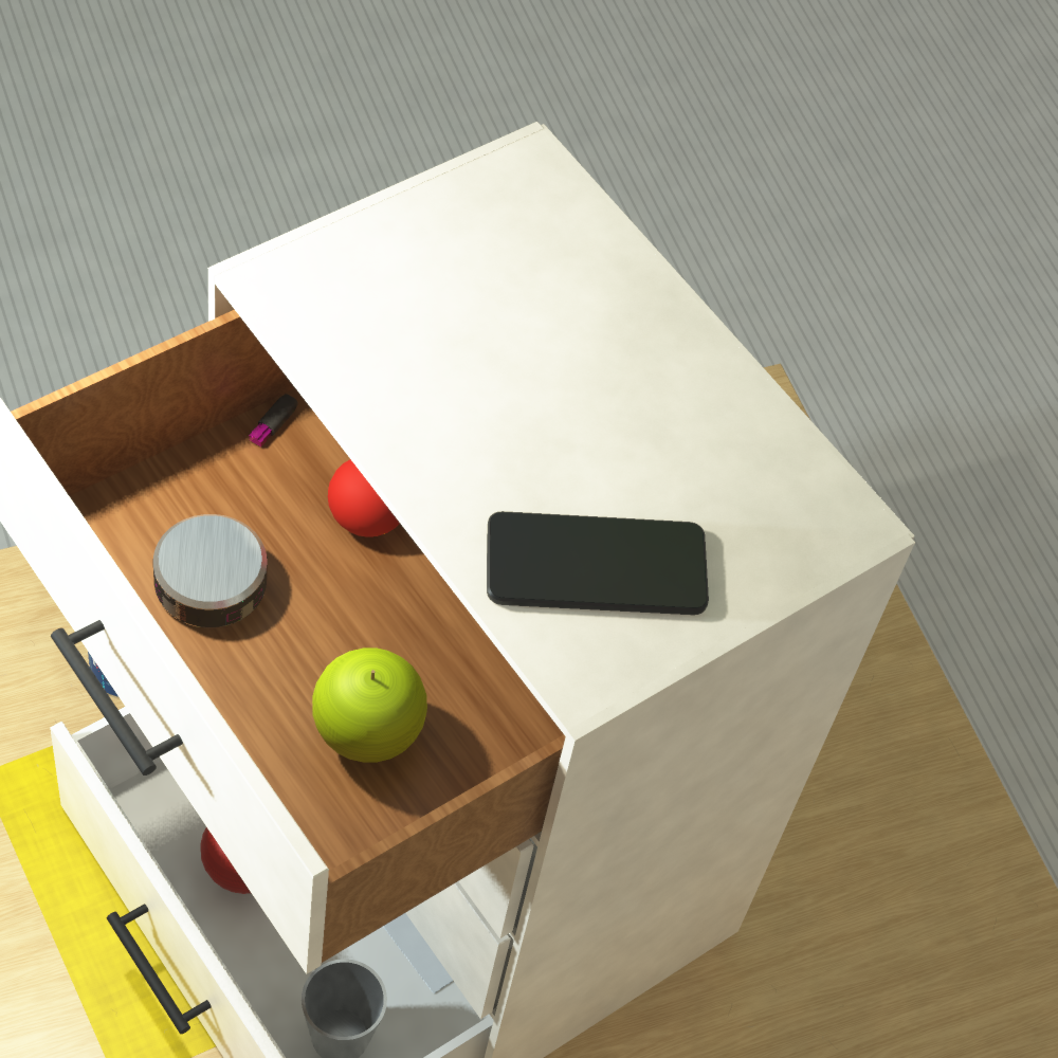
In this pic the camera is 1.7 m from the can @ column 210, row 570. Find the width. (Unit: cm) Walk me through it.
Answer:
Distance = 170.0 cm (given)
Opposite edges: (153, 571), (266, 571)
Size in the image = 266 - 153 = 113 px
Focal length ≈ 2260 px
Actual size = distance * size in the image / focal length = 170.0 * 113 / 2260 = 8.5 cm
